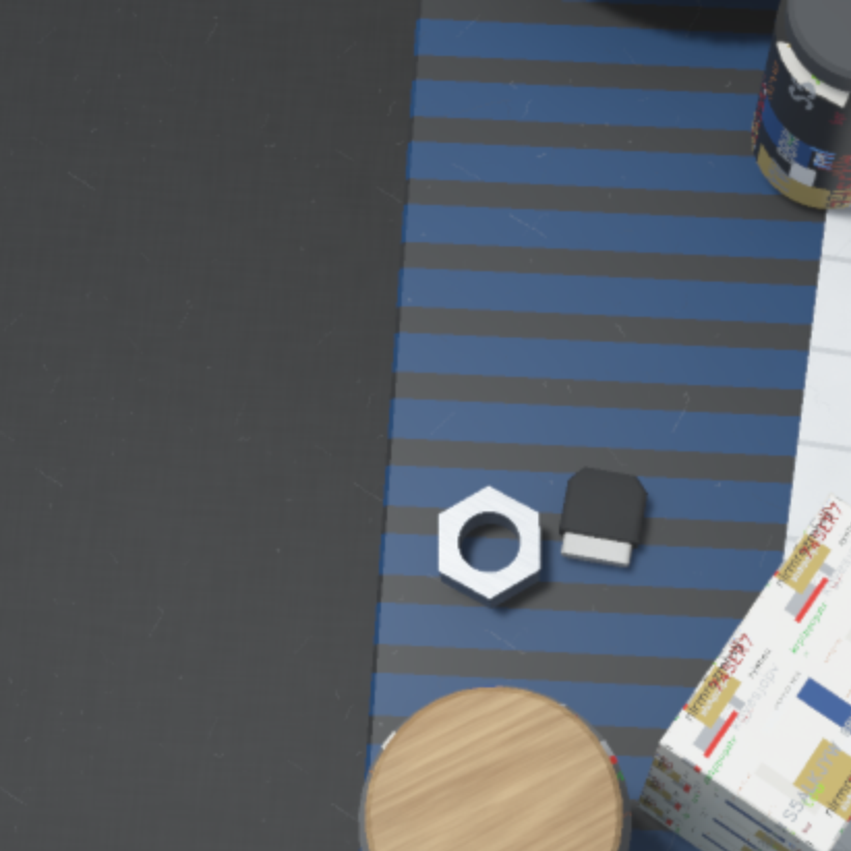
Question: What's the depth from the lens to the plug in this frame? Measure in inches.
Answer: 33.1 in

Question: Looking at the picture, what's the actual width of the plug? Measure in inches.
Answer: 1.2 in

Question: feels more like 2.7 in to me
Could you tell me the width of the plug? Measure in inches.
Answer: 1.2 in

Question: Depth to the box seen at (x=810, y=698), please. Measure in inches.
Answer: 26.2 in

